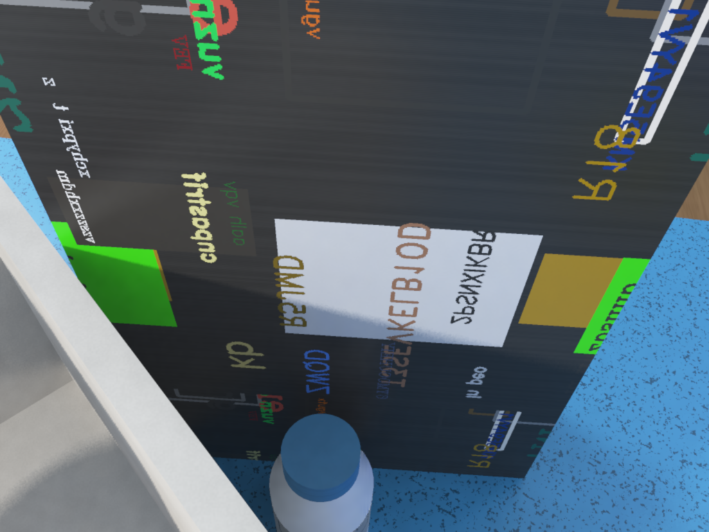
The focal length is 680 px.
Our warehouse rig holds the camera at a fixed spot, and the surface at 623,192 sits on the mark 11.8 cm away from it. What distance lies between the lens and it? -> 11.8 cm
